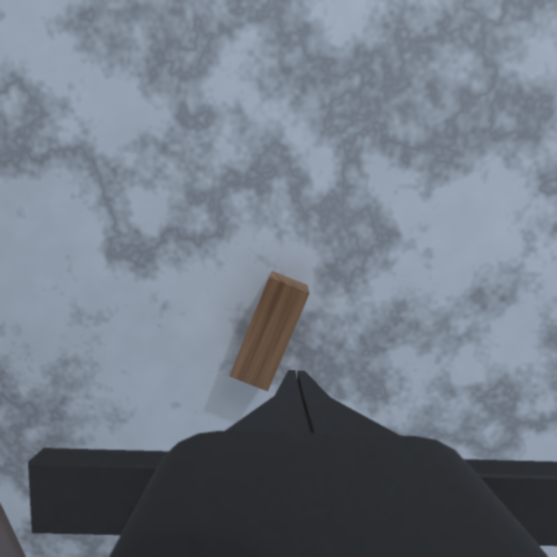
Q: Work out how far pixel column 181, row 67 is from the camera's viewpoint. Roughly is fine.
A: 22 centimeters.
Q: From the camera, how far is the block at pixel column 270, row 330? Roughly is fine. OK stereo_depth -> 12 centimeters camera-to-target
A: 12 centimeters.
